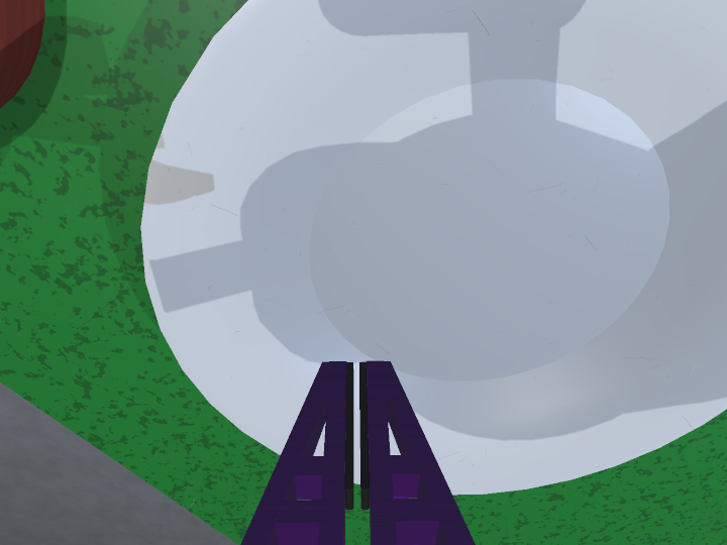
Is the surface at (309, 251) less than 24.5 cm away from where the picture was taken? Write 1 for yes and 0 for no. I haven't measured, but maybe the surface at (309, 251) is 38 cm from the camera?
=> 1
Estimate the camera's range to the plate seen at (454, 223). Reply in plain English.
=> The depth is 14.4 cm.
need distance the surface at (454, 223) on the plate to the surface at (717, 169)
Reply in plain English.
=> Just about 6.8 cm.
